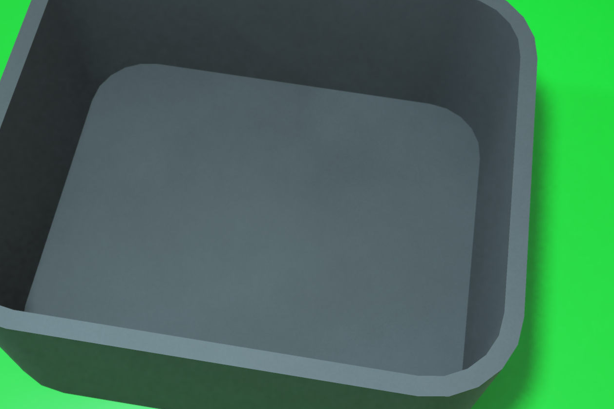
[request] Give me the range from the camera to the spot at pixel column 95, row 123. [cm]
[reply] Around 37.4 cm.
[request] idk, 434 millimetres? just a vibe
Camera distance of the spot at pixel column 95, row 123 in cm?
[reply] Around 37.4 cm.
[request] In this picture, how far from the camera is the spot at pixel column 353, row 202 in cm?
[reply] Around 36 cm.
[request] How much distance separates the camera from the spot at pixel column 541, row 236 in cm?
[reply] Around 35.8 cm.
